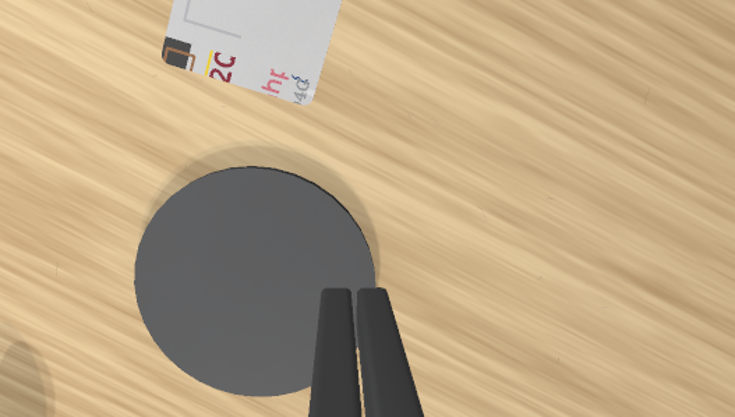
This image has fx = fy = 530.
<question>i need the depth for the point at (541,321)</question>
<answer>About 0.203 meters from the camera.</answer>
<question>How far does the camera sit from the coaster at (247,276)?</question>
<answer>0.19 meters from the camera.</answer>
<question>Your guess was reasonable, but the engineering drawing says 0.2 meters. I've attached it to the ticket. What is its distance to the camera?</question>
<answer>The answer is 0.2 meters.</answer>
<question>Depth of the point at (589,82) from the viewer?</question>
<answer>The depth is 0.191 meters.</answer>
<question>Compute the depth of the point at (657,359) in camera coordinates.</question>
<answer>It's 0.219 meters away.</answer>
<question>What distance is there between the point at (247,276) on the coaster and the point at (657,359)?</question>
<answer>0.161 meters</answer>
